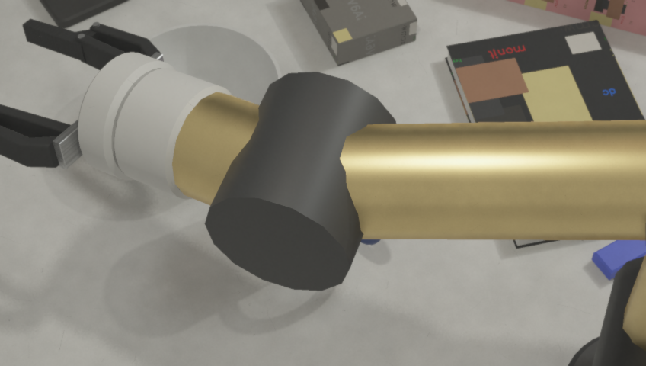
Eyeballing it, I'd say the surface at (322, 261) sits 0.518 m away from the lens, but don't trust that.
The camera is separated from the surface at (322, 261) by 0.692 m.
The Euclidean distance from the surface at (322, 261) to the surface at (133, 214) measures 0.358 m.
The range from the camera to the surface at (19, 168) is 1.042 m.
